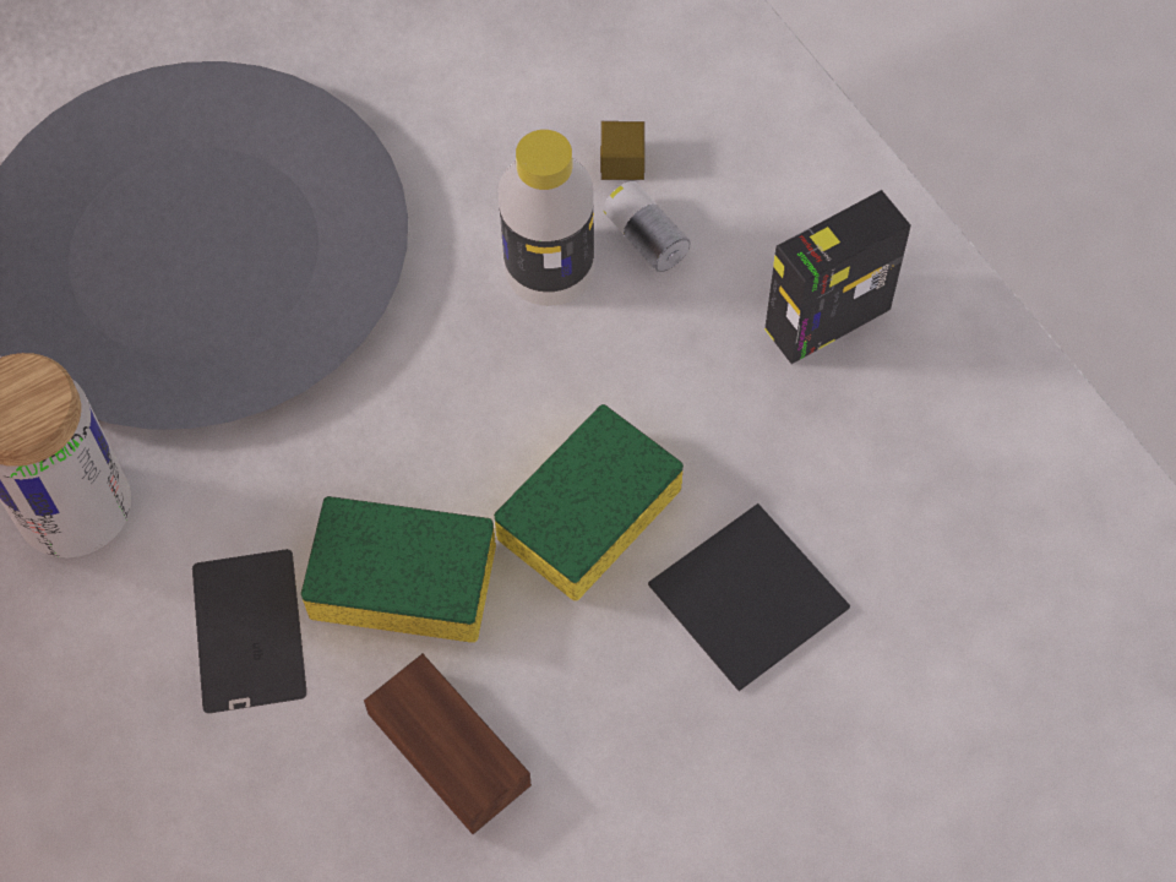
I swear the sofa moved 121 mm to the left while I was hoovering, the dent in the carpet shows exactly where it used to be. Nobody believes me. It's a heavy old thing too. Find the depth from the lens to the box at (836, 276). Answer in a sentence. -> Seen from the camera, the box at (836, 276) lies at a depth of 1043 mm.
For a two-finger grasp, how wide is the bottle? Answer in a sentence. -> In reality, the bottle is 51 mm wide.
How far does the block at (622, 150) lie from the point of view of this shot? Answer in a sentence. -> The range from the camera to the block at (622, 150) is 1143 mm.
